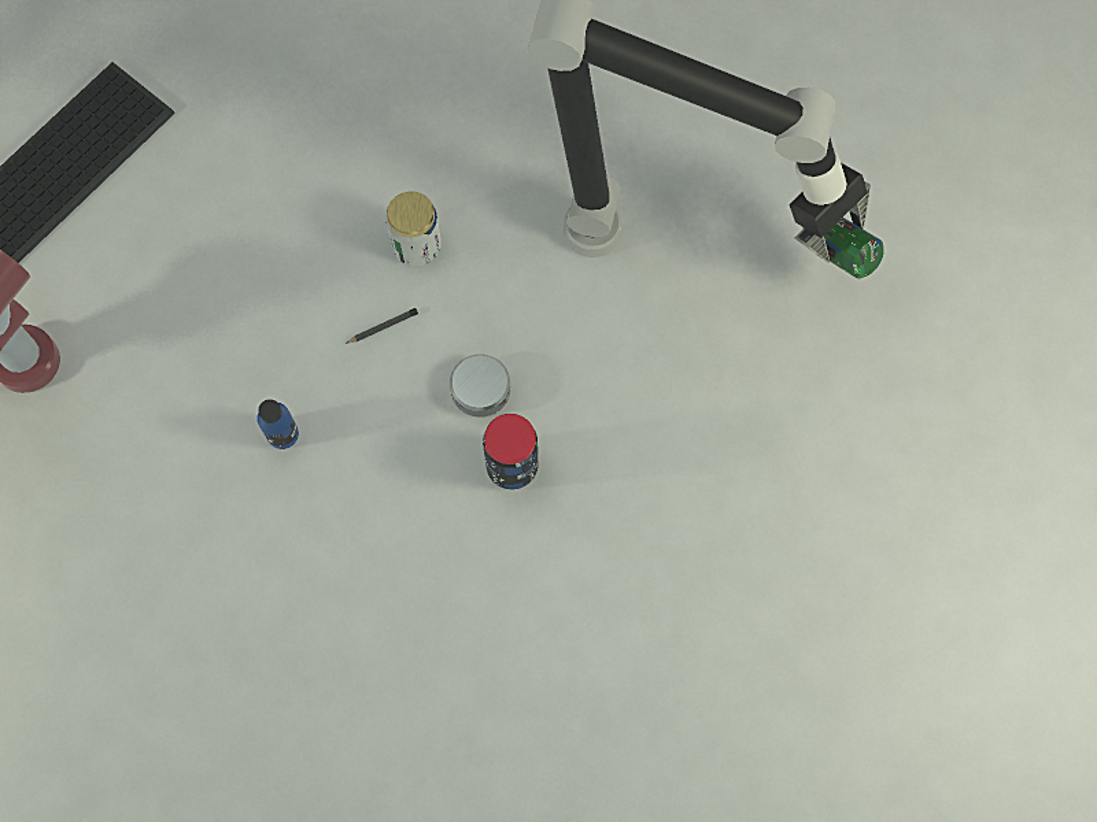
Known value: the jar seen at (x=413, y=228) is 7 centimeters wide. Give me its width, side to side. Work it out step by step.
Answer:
Real size = 7.0 cm, as given
So the width is 7.0 cm.
